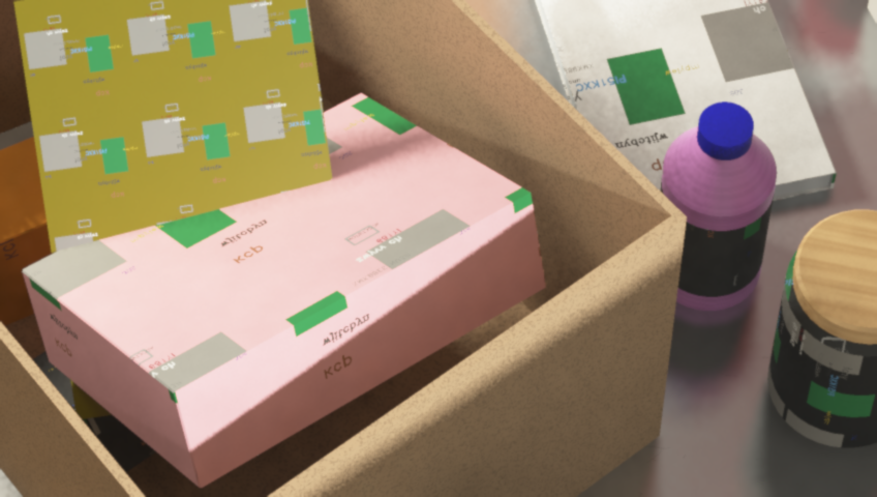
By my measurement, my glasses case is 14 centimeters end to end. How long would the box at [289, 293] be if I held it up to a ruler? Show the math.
Distance ≈ 133.0 cm
Opposite edges: (86, 391), (500, 175)
Apparent size = √((500 − 86)² + (391 − 175)²) = 467 px
Focal length ≈ 2590 px
True size = distance × apparent size / focal length = 133.0 × 467 / 2590 = 24.0 cm
